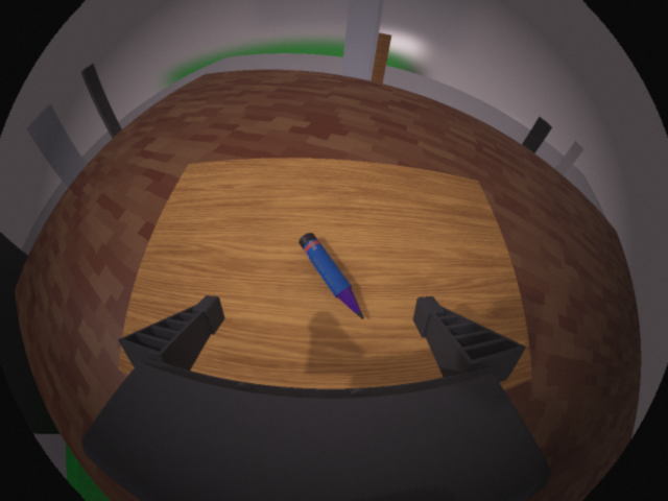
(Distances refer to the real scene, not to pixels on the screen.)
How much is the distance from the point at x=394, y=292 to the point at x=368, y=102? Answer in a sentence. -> Measured point to point, the point at x=394, y=292 and the point at x=368, y=102 are 17 in apart.
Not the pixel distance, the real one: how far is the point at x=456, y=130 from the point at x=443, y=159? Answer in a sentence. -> Measured in 3D, the distance from the point at x=456, y=130 to the point at x=443, y=159 is 6.4 in.
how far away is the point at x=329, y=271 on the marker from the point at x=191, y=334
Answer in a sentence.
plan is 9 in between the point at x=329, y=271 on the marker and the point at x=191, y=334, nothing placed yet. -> The segment joining the point at x=329, y=271 on the marker and the point at x=191, y=334 has a length of 5.1 in.
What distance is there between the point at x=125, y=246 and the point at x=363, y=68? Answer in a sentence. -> Between the point at x=125, y=246 and the point at x=363, y=68, the distance is 50.7 in.
